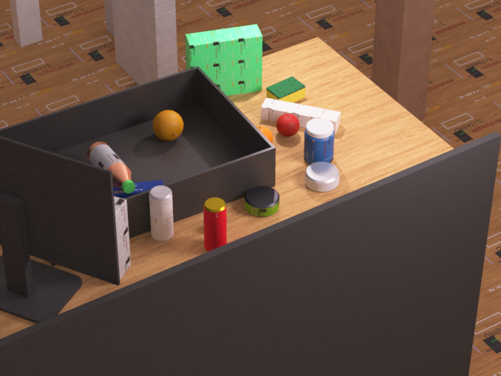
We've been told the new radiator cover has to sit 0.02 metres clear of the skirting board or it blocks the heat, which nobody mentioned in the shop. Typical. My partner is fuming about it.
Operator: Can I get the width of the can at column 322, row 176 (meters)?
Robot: 0.08 metres
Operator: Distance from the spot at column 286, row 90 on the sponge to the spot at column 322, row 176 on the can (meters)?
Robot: 0.37 metres
